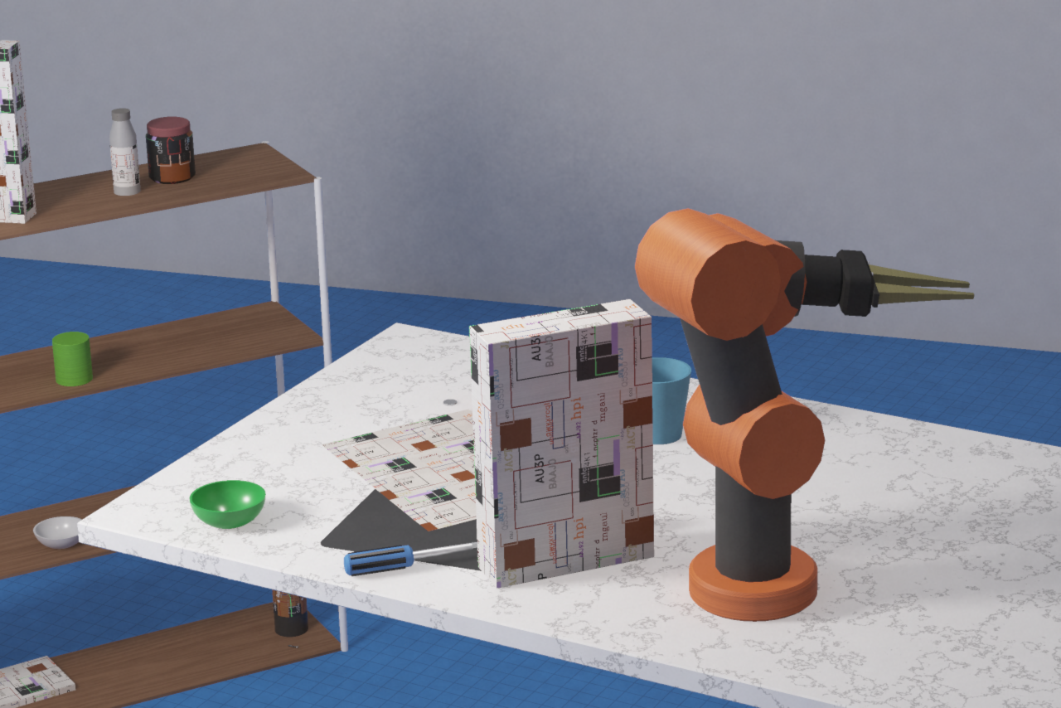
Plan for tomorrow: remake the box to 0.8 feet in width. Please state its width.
0.7 feet or so.
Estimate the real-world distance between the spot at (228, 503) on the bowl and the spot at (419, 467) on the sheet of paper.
Around 0.8 feet, point to point.
